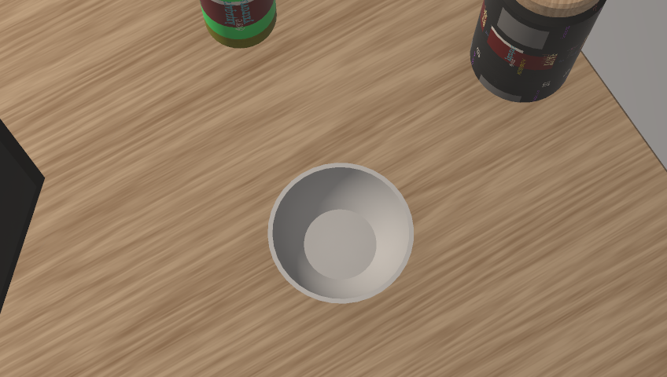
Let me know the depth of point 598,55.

1523 millimeters

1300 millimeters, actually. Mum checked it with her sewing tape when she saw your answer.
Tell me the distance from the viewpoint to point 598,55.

1300 millimeters

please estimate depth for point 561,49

591 millimeters

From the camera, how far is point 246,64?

670 millimeters

